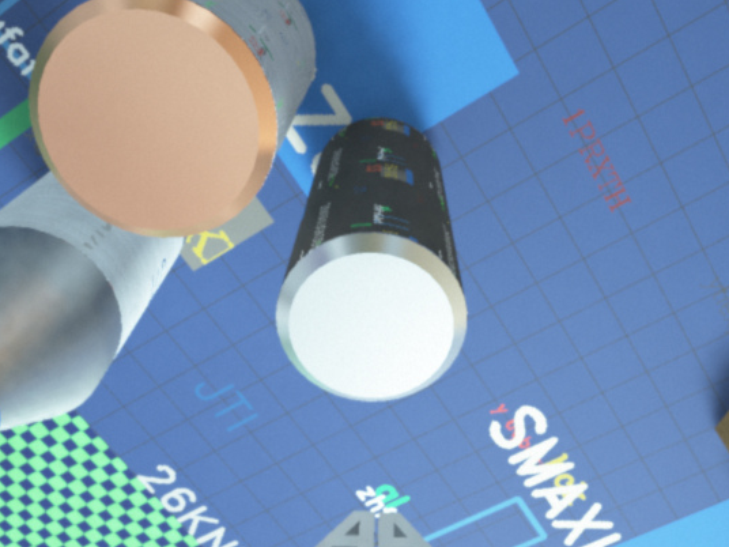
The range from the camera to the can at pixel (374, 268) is 20.5 cm.
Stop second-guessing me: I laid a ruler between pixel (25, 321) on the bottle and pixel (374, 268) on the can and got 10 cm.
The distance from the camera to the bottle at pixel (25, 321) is 21.8 cm.
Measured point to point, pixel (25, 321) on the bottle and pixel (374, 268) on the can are 10 cm apart.
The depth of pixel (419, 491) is 40.7 cm.
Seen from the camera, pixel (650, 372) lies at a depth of 37.1 cm.
